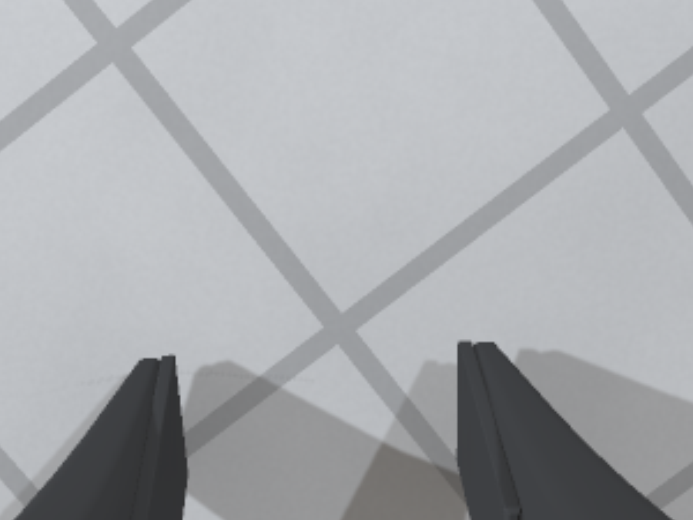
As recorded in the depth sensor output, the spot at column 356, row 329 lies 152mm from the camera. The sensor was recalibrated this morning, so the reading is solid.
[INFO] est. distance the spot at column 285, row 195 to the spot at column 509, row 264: 32mm.
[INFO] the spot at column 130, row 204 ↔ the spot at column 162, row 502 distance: 40mm.
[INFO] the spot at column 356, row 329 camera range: 152mm.
